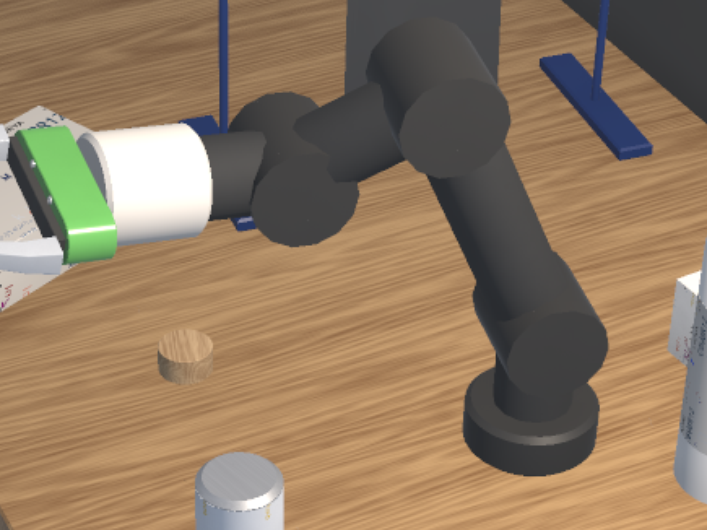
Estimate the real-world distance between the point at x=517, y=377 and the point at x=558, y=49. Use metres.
0.6
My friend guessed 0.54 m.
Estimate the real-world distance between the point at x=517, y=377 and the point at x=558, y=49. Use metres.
0.6
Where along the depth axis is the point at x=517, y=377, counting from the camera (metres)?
1.55
